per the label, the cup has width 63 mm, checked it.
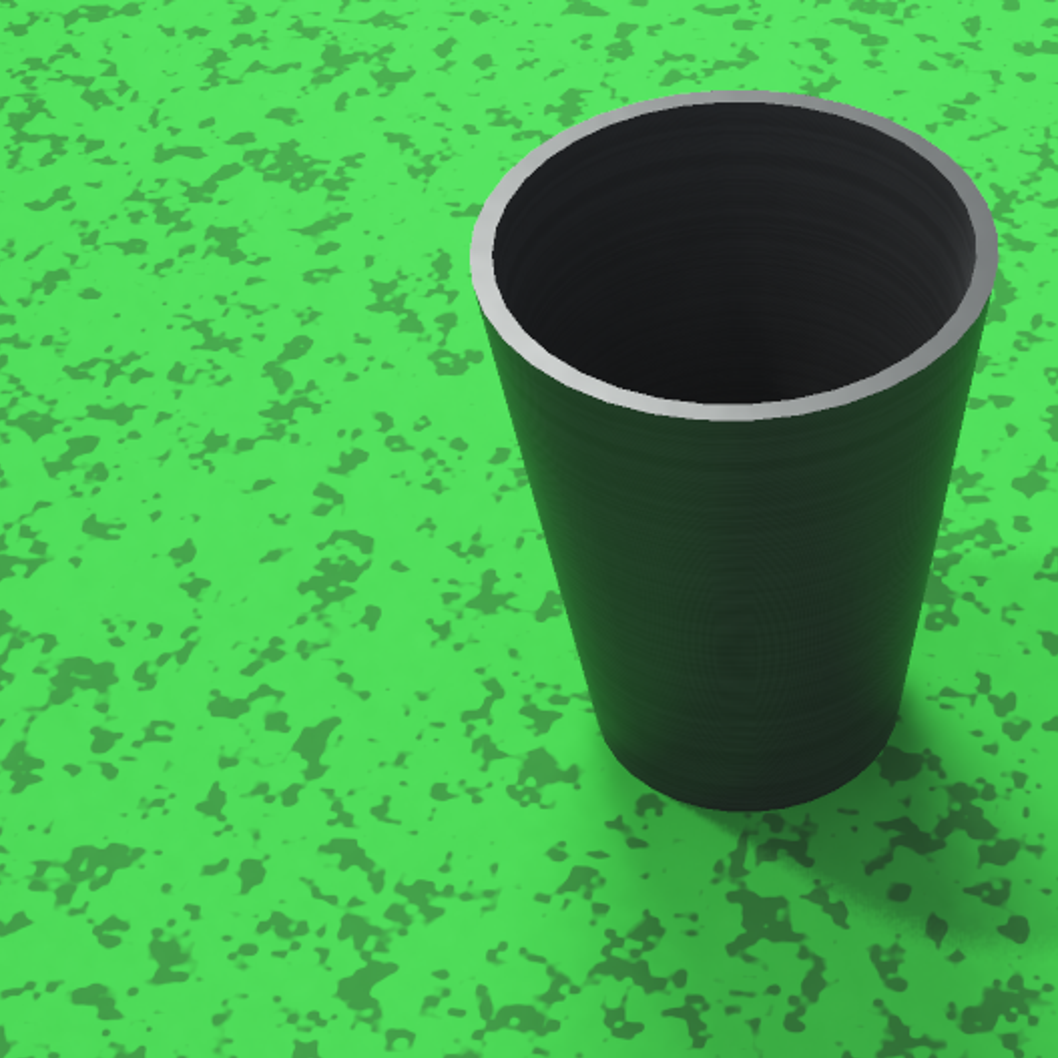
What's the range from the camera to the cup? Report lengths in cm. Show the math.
Physical size = 6.3 cm (as stated)
Edge pixels: (504, 395), (945, 493)
Size in pixels = sqrt((945 - 504)^2 + (493 - 395)^2) = 452 px
Focal length: about 2430 px
Distance = focal length * physical size / size in pixels = 2430 * 6.3 / 452 = 33.9 cm
